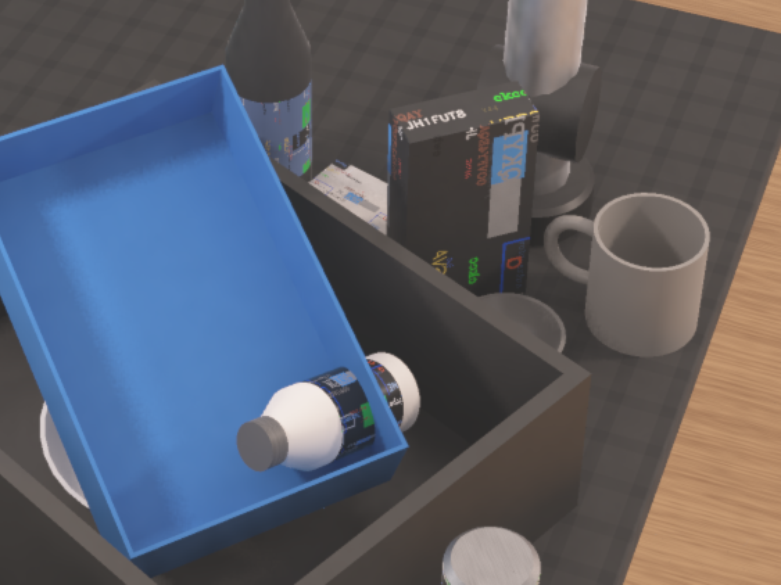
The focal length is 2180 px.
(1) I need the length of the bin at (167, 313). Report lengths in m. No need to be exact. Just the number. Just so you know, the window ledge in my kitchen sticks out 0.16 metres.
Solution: 0.3
